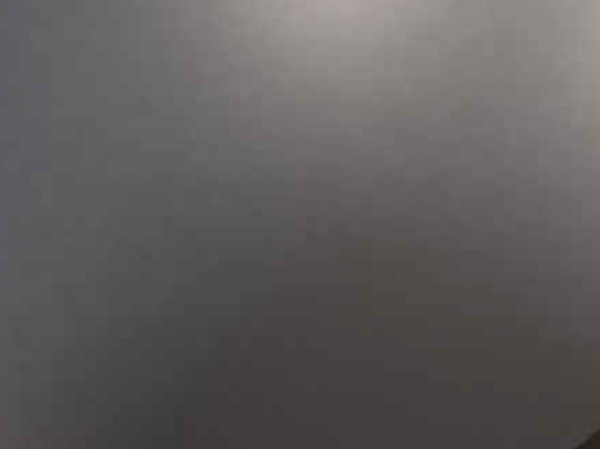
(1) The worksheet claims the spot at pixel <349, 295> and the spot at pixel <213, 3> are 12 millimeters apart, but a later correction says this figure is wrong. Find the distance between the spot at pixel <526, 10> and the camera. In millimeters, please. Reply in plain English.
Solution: 18 millimeters.
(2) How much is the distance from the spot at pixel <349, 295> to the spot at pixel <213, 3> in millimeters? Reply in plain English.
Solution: Around 14 millimeters.
